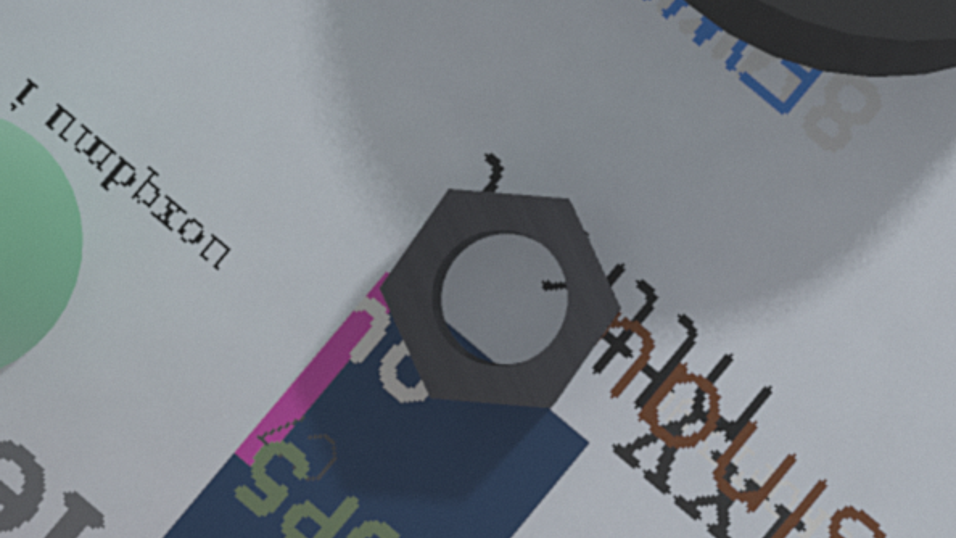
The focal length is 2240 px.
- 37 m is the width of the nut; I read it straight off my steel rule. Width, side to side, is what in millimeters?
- 37 m can't be right. It looks like about 37 mm.
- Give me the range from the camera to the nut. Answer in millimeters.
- Approximately 343 mm.
